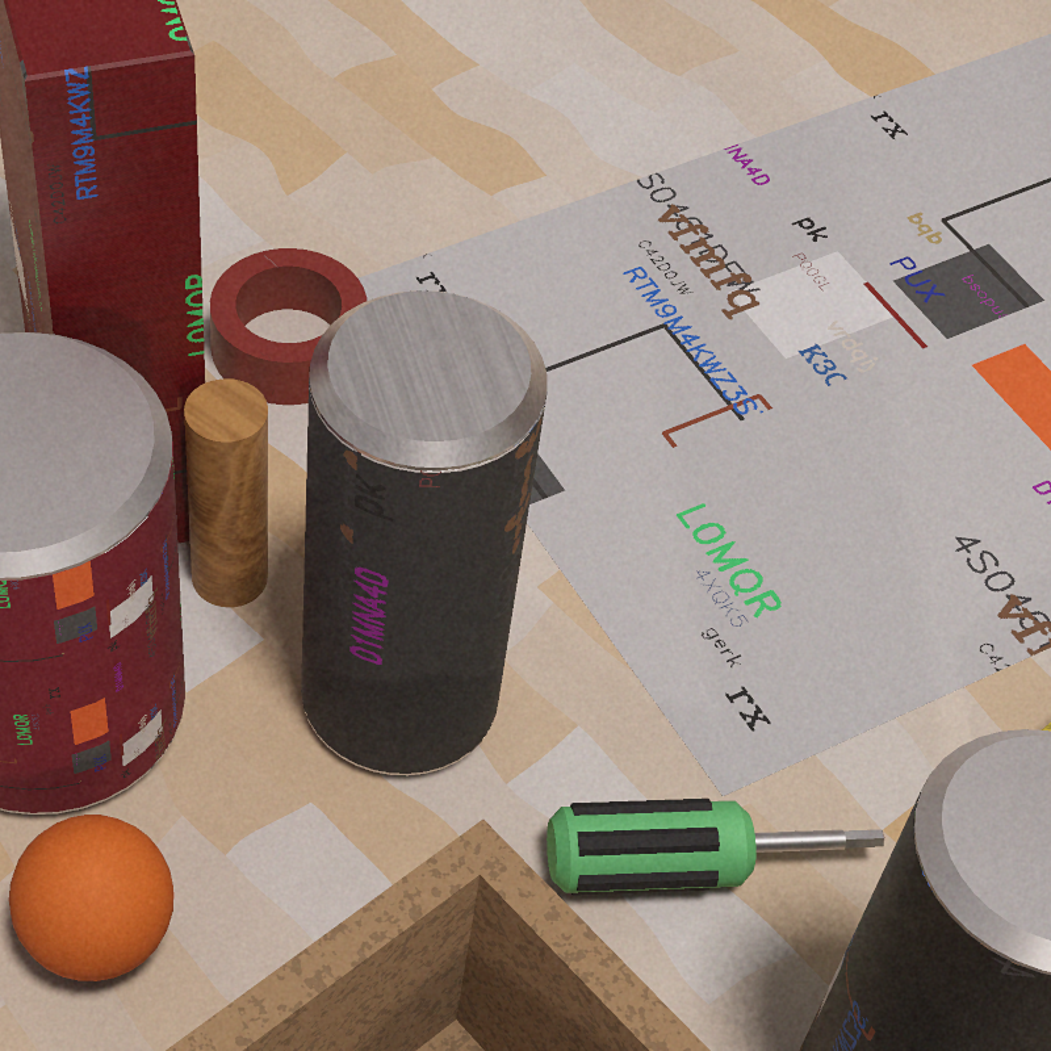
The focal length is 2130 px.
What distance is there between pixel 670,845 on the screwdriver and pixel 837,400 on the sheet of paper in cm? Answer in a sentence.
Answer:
A straight line from pixel 670,845 on the screwdriver to pixel 837,400 on the sheet of paper would be 18.2 cm long.
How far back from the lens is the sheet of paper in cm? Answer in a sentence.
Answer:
Relative to the camera, the sheet of paper sits at a depth of 64.4 cm.
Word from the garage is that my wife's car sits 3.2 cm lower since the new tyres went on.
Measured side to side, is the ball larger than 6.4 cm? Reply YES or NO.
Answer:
NO
